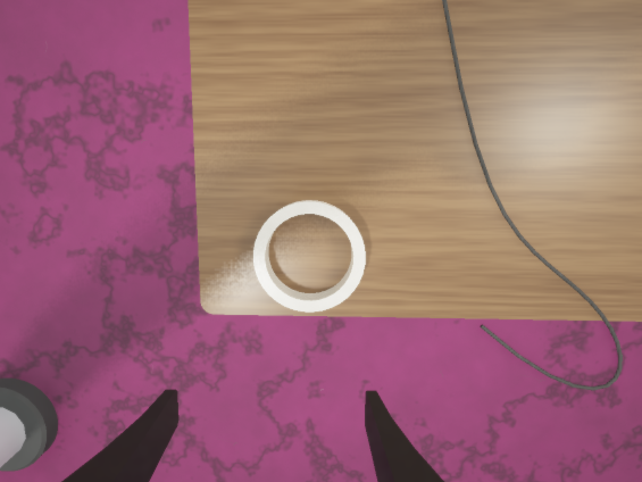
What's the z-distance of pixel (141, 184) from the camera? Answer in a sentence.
The camera is 37.2 cm from pixel (141, 184).
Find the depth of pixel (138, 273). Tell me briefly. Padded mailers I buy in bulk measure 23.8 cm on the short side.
38.5 cm or so.
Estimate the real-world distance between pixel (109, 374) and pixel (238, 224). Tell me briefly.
Approximately 19.8 cm.
